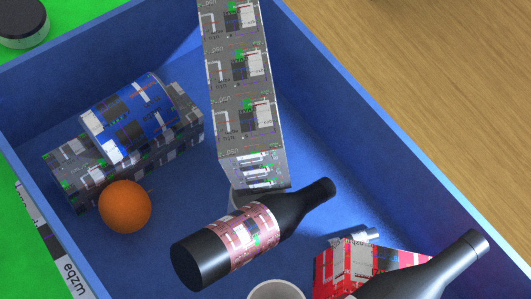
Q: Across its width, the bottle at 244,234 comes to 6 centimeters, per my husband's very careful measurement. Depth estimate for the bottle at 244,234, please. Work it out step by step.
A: Real size ≈ 6.0 cm (as stated)
Edge pixels: (242, 207), (268, 250)
Size in the image = √((268 - 242)² + (250 - 207)²) = 50 px
Focal length ≈ 640 px
Distance from the camera = focal length × real size / size in the image = 640 × 6.0 / 50 = 76.8 cm
